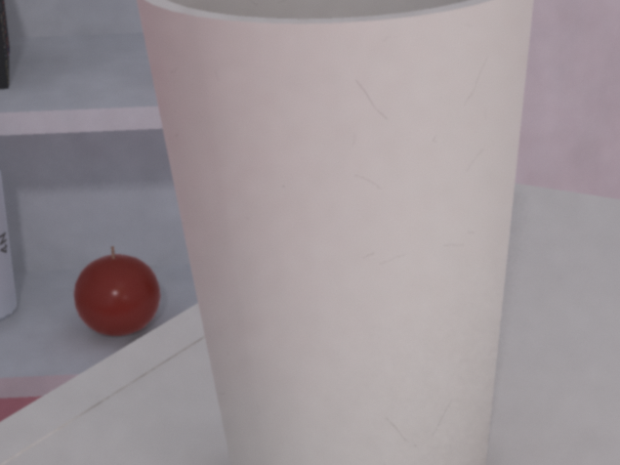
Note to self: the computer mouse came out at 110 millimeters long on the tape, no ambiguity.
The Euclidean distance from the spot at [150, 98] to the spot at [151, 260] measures 286 millimeters.
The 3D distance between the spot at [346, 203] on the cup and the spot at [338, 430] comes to 42 millimeters.
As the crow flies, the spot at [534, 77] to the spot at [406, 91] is 927 millimeters.
